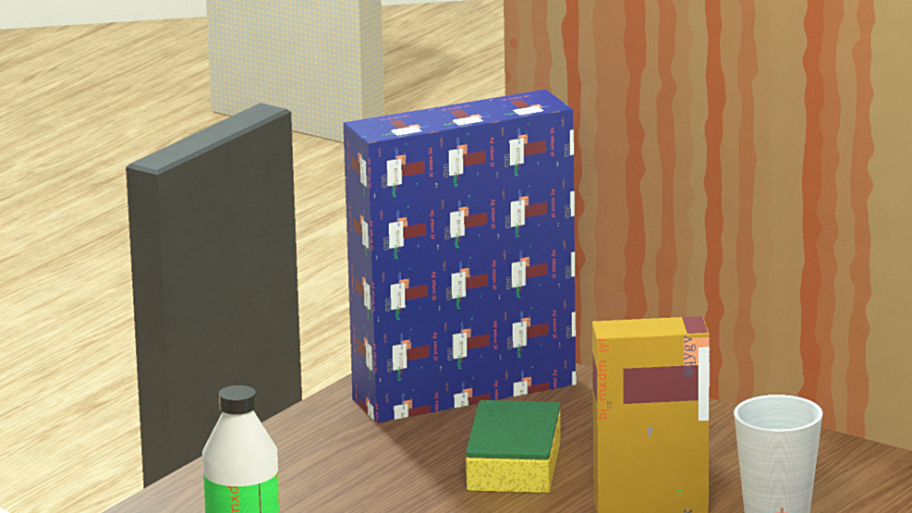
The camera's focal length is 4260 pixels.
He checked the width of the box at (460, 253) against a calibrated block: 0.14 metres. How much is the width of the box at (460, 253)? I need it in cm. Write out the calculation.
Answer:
Physical size ≈ 14.0 cm, as given
No estimate is needed, so the answer is 14.0 cm.
